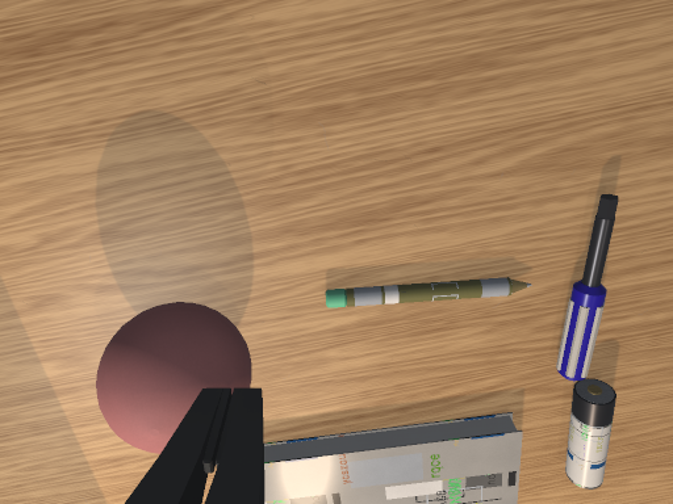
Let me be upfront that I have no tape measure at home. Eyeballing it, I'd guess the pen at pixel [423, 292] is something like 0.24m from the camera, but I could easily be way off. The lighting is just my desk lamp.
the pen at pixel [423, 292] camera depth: 0.221m
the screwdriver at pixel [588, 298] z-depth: 0.219m
